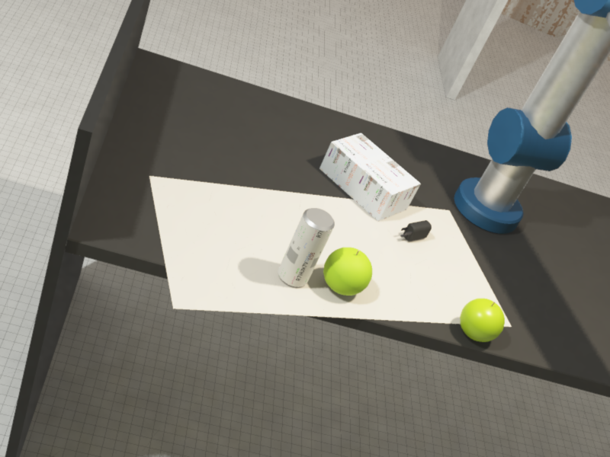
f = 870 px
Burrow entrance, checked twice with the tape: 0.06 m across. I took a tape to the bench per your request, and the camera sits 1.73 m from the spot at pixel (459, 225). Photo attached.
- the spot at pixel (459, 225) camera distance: 1.73 m
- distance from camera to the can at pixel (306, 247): 1.37 m
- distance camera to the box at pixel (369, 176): 1.63 m
